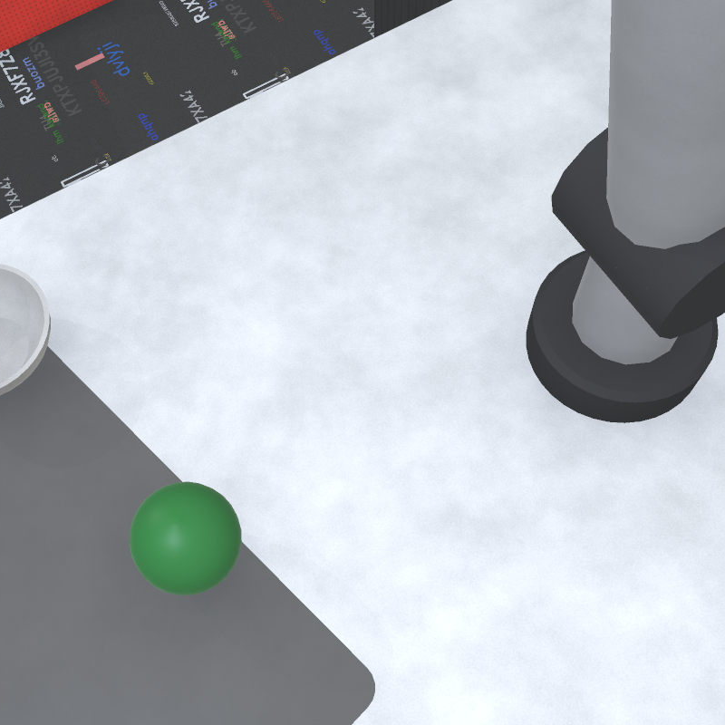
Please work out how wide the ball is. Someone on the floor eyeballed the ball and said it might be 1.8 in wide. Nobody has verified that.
About 2.2 in.

